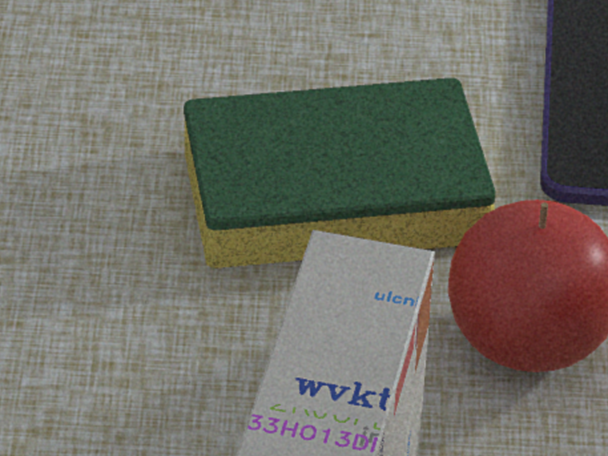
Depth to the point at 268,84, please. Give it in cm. Estimated at 109.5 cm.
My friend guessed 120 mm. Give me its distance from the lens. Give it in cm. Depth: 109.5 cm.
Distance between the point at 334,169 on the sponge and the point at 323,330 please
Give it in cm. Roughly 16.9 cm.
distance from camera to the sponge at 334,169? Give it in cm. That's 101.9 cm.
